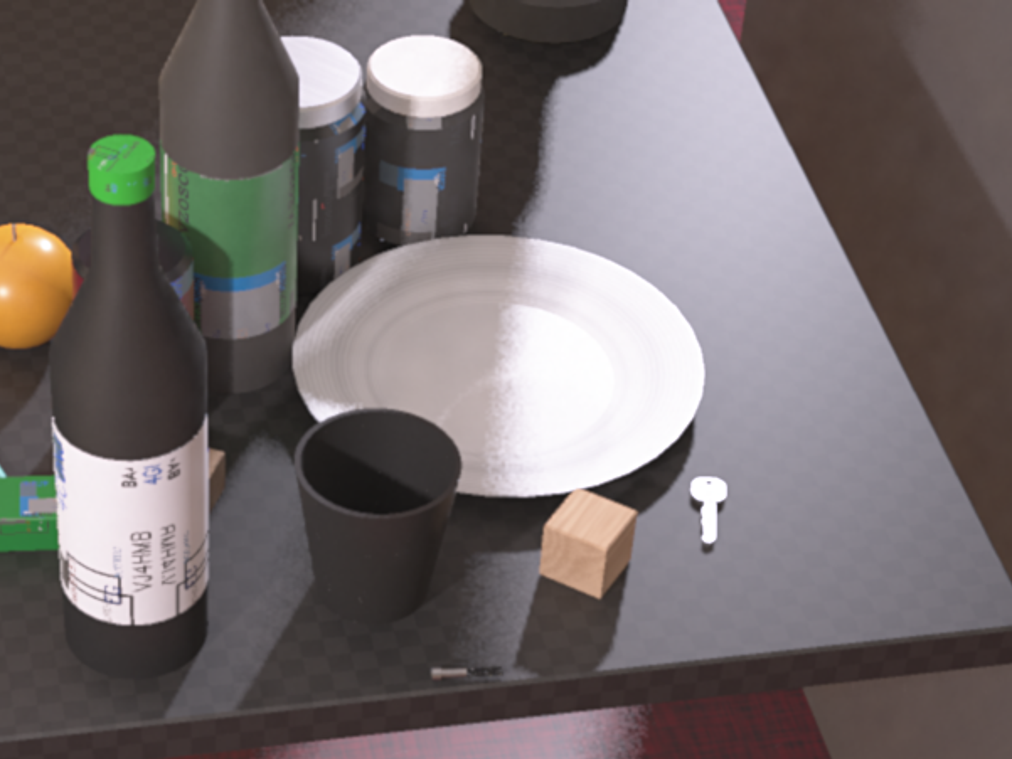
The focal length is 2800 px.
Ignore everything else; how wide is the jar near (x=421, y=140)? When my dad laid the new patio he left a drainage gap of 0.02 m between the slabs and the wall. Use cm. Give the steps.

Depth ≈ 165.4 cm
Edges: (366, 141), (480, 141)
Size in the image = 480 − 366 = 114 px
True size = depth × size in the image ÷ focal length = 165.4 × 114 ÷ 2800 = 6.7 cm
